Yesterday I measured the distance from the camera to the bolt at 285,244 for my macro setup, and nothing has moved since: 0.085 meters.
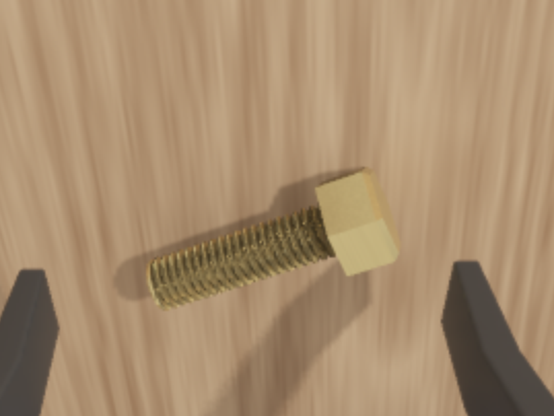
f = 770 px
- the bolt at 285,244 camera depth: 0.085 meters
